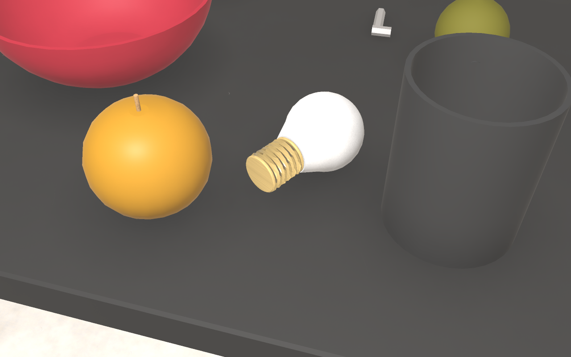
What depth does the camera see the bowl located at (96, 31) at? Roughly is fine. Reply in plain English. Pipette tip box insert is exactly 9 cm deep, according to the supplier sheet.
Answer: The bowl located at (96, 31) sits about 51 cm away.
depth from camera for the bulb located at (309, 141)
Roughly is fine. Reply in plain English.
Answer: It's about 36 cm away.
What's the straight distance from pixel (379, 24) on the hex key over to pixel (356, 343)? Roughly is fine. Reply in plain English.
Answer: Somewhere around 31 cm.
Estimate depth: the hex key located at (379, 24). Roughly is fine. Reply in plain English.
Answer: Somewhere near 52 cm.
